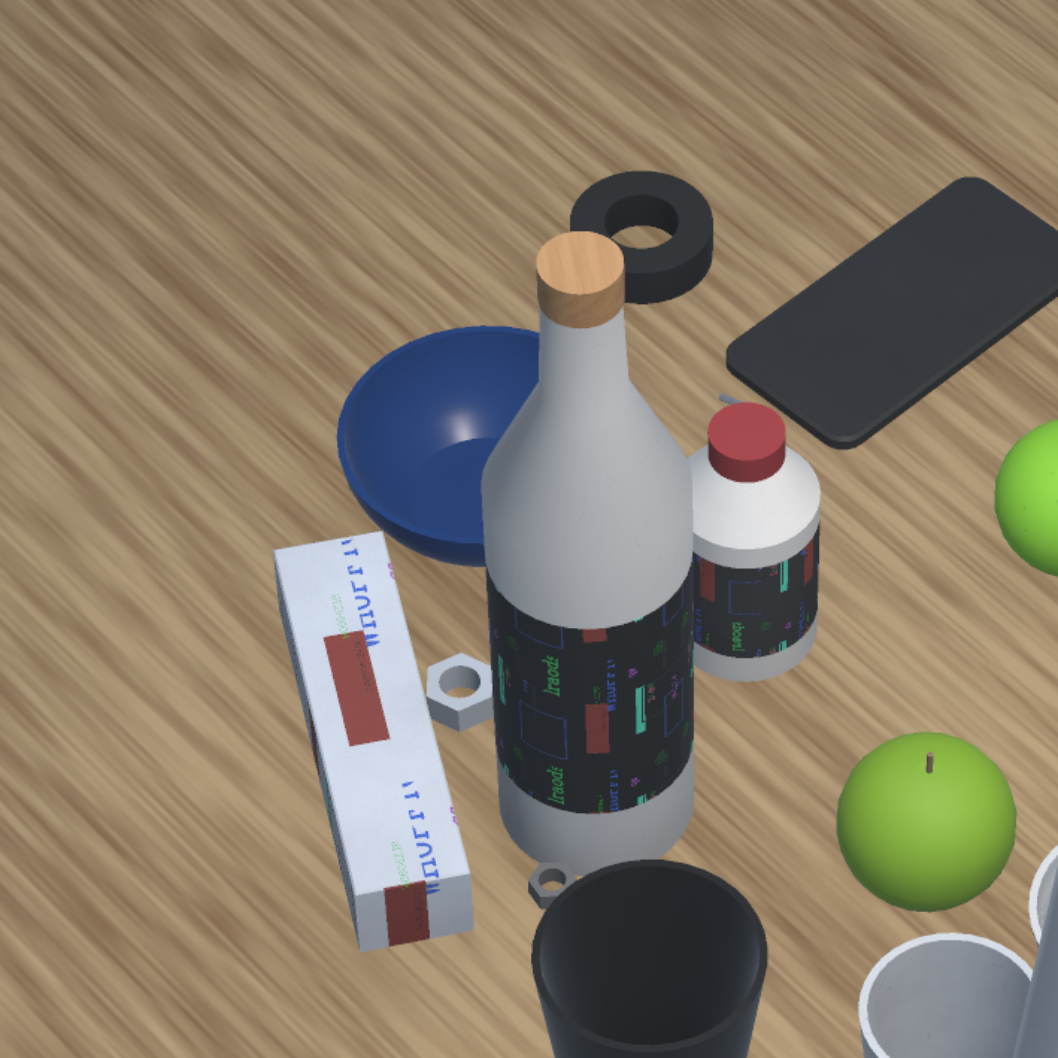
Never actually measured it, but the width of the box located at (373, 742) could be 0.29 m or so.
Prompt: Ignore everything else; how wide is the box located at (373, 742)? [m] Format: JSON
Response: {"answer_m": 0.05}

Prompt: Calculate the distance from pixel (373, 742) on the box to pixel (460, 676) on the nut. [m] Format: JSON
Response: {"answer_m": 0.07}

